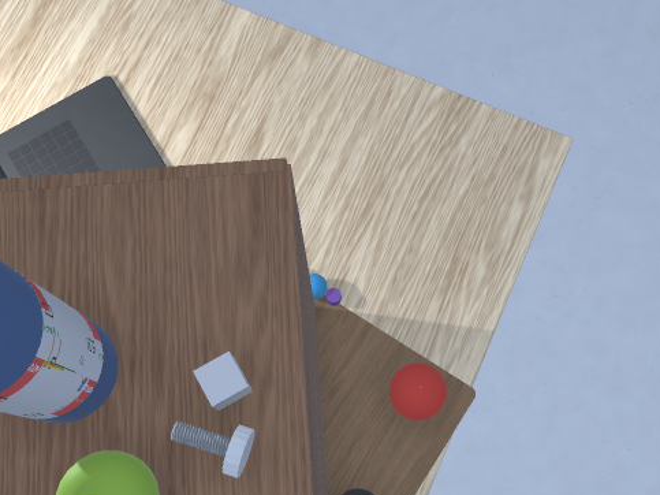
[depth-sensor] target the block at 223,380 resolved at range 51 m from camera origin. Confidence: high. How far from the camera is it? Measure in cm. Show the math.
51 m can't be right, so I'll go by the picture.
Physical span: about 3.2 cm
Edges: (203, 391), (240, 371)
Span in pixels = sqrt((240 - 203)^2 + (391 - 371)^2) = 42 px
Focal length: about 760 px
Depth = focal length * physical span / span in pixels = 760 * 3.2 / 42 = 57.9 cm
